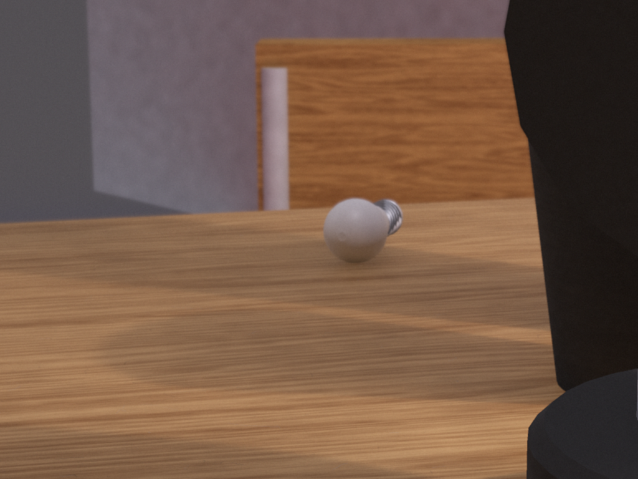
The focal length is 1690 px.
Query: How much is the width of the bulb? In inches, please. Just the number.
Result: 1.1
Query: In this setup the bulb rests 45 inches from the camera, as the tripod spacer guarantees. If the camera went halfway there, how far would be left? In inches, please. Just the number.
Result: 22.5
